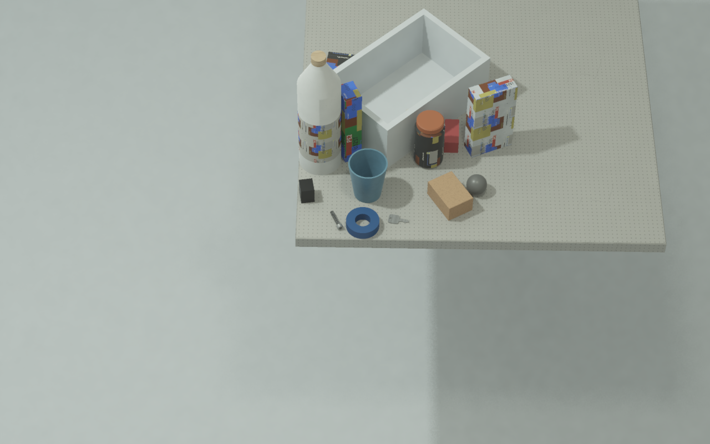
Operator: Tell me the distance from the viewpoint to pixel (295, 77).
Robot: Pixel (295, 77) sits about 4.92 meters away.
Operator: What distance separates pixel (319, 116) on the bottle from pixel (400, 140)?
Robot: It comes to 0.21 meters.
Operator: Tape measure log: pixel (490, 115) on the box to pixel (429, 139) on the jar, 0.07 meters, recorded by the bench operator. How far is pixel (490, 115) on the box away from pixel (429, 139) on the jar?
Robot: The answer is 0.07 meters.
